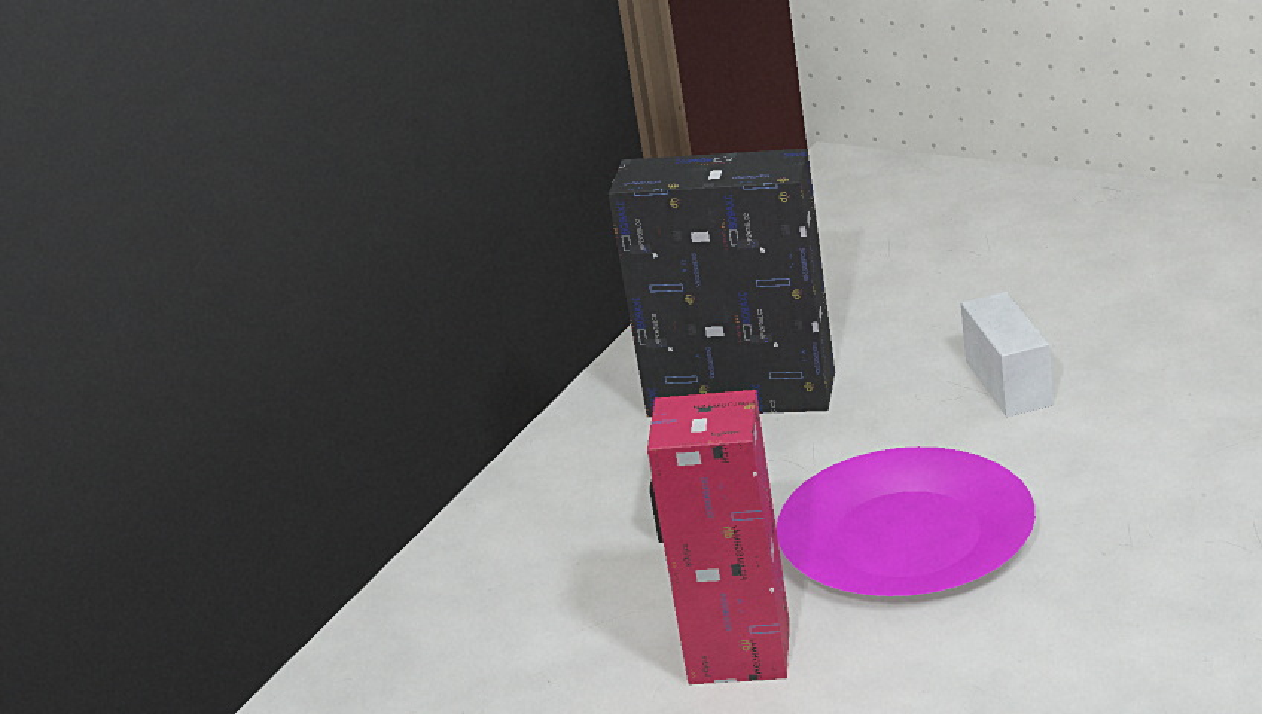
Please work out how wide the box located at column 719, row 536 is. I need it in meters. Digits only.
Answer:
0.08
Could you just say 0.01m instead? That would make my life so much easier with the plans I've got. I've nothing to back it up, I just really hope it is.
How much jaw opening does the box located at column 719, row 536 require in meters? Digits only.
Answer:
0.08
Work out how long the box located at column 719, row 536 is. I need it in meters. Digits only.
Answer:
0.21
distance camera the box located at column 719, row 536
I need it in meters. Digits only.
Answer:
1.6
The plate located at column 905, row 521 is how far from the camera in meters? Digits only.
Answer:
1.79
